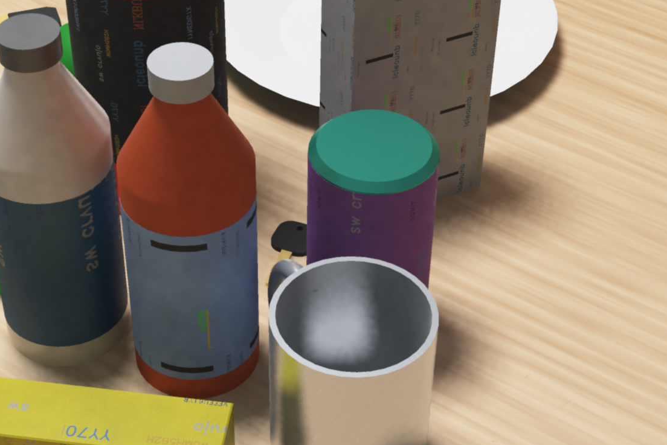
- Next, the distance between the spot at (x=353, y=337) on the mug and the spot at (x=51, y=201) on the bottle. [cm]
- About 16.3 centimetres, straight-line.
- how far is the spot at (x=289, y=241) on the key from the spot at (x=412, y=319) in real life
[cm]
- approx 16.5 centimetres
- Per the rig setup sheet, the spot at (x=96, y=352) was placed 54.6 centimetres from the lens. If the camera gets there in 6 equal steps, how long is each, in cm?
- That comes to 9.1 centimetres.
